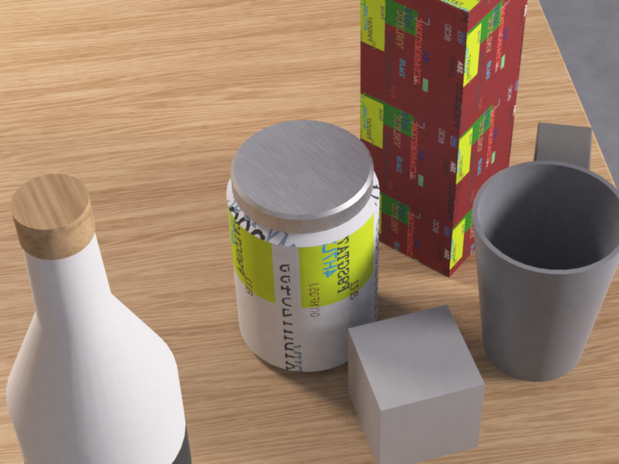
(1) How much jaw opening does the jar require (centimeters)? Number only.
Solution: 8.5
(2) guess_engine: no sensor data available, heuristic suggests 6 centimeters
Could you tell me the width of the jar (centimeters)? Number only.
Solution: 8.5
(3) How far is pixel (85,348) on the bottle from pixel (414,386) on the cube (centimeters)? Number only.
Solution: 24.9
